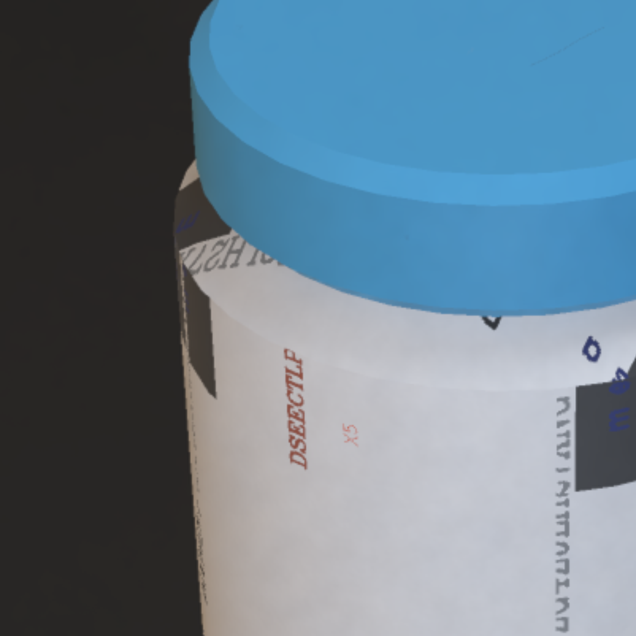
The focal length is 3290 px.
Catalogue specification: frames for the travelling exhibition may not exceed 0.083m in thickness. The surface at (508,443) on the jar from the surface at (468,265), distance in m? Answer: 0.018
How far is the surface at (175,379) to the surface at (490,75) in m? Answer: 1.629
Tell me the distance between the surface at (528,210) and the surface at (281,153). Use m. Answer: 0.024
